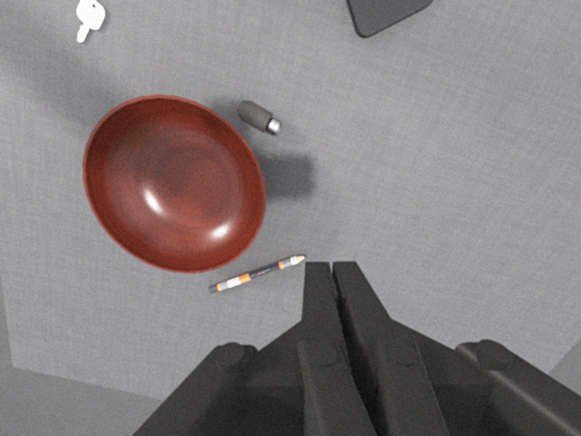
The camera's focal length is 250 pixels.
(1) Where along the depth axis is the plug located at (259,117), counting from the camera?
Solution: Roughly 26.1 cm.
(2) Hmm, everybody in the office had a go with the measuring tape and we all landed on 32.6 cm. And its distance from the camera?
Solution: 32.6 cm.
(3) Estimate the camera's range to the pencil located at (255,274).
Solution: Roughly 42.8 cm.
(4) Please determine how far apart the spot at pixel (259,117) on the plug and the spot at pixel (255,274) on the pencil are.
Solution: Roughly 24.8 cm.
